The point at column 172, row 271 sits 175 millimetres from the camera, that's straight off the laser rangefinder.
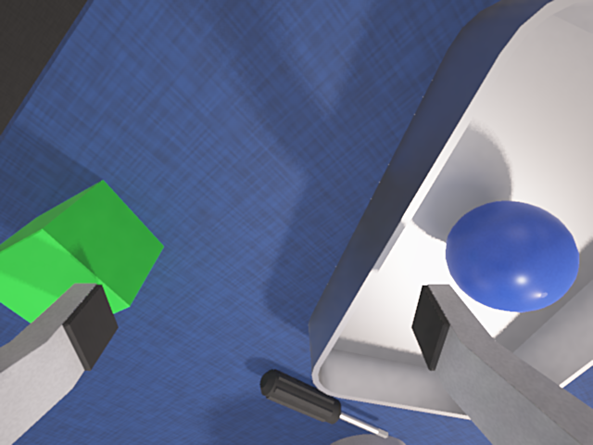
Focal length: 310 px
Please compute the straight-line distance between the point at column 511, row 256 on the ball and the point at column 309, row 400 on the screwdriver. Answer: 170 millimetres
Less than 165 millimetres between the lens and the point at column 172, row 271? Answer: nope
